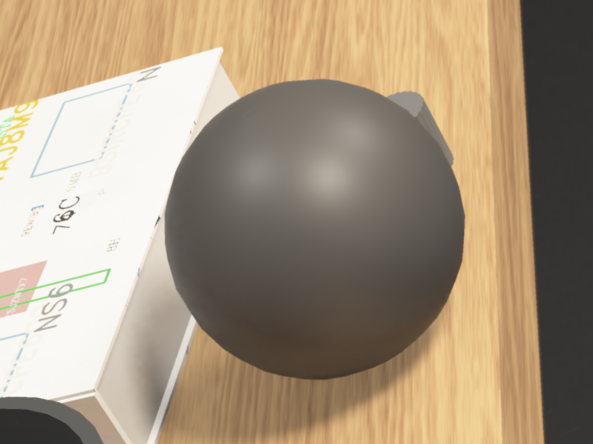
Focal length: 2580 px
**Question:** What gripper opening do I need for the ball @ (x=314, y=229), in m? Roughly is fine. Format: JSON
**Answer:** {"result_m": 0.07}

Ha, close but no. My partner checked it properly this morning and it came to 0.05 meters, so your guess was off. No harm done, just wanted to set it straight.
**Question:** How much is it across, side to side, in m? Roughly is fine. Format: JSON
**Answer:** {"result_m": 0.05}

